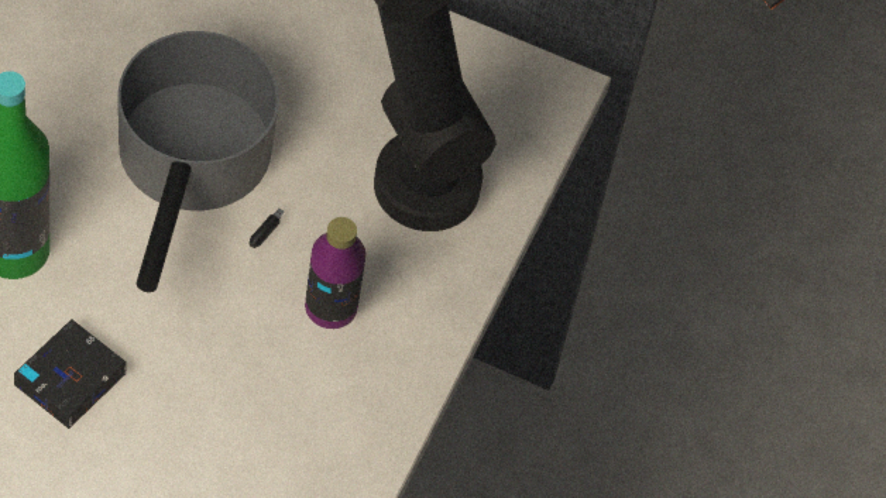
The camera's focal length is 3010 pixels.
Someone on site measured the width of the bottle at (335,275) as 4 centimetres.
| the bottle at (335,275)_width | 4 centimetres. |
